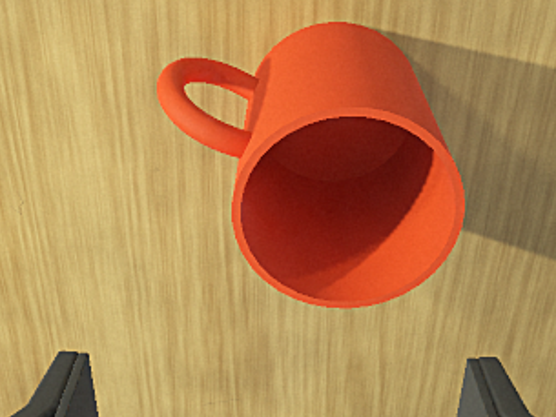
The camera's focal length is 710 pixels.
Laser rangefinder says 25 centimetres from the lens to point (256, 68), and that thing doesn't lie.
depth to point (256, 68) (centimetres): 25
